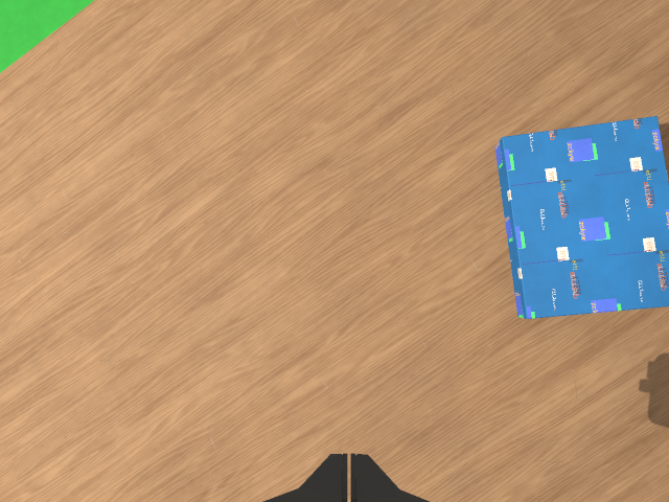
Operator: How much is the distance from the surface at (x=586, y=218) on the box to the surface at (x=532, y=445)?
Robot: ~21.6 centimetres
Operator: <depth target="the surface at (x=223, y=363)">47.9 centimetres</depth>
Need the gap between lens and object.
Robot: 47.9 centimetres
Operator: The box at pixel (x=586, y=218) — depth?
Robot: ~41.3 centimetres
